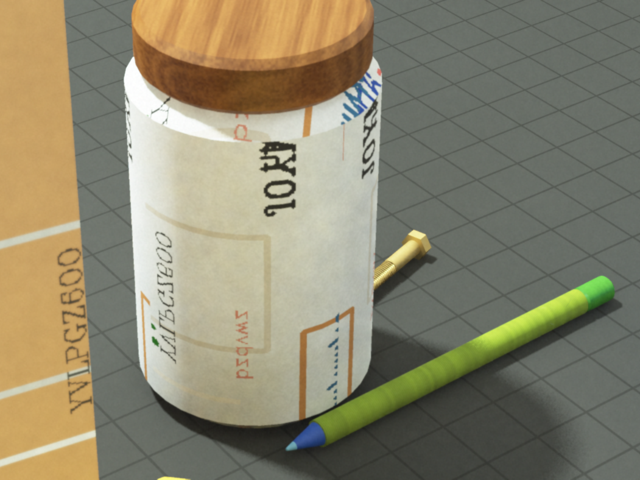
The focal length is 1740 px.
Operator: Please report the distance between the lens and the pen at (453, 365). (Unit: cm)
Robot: I'd estimate 48.8 cm.
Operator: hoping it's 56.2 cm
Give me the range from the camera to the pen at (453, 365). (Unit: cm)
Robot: Depth: 48.8 cm.
